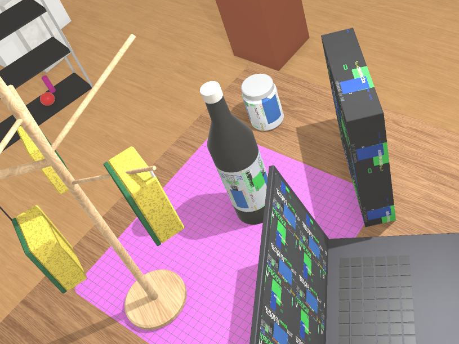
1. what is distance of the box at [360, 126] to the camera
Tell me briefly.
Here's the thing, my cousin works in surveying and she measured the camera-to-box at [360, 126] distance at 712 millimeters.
Based on your figure, 712 millimeters.
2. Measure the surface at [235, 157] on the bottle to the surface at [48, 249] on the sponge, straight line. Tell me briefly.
It comes to 250 millimeters.
